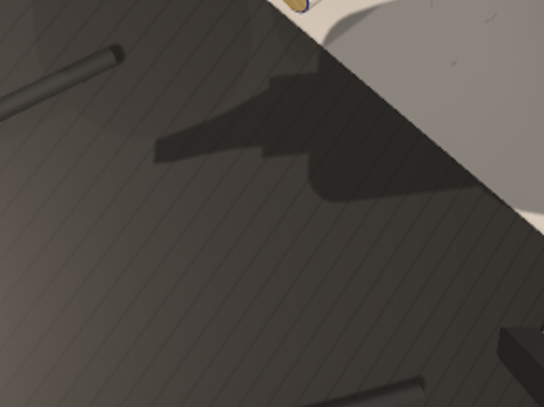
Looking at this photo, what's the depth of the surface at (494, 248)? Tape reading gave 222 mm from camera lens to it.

222 mm.

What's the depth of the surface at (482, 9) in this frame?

214 mm.

